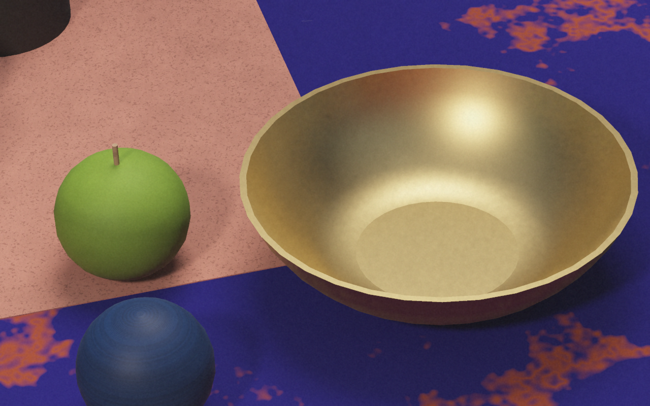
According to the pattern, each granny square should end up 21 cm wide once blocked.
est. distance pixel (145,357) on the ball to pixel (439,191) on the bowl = 20.9 cm
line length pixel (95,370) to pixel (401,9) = 36 cm
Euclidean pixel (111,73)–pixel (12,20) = 5.9 cm
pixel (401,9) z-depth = 109.1 cm
